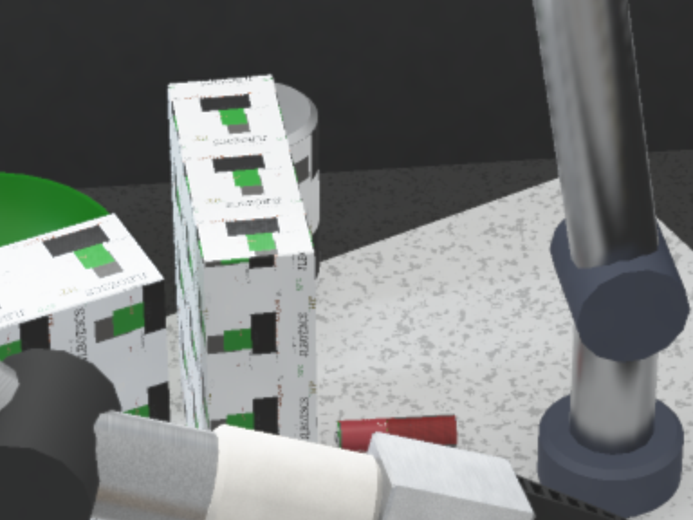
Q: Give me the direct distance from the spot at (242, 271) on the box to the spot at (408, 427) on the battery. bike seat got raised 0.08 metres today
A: 0.23 metres
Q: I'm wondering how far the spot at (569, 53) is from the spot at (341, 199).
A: 0.42 metres
